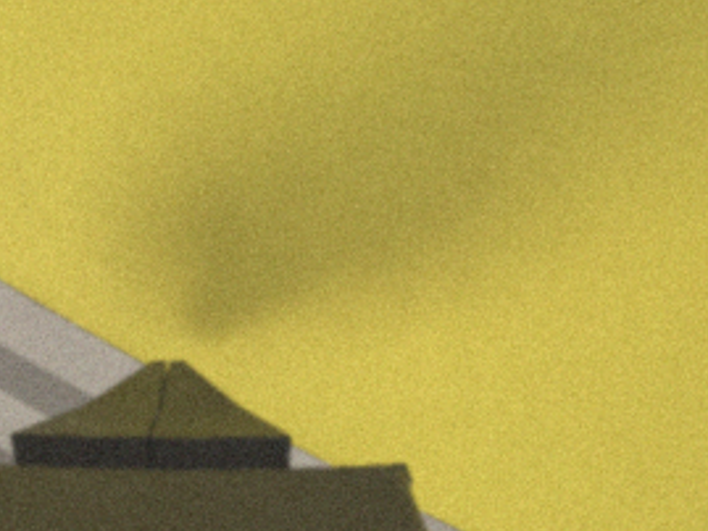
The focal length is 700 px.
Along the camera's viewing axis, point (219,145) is 16.4 cm out.
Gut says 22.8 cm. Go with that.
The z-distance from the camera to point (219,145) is 16.4 cm.
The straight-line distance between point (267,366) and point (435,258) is 5.4 cm.
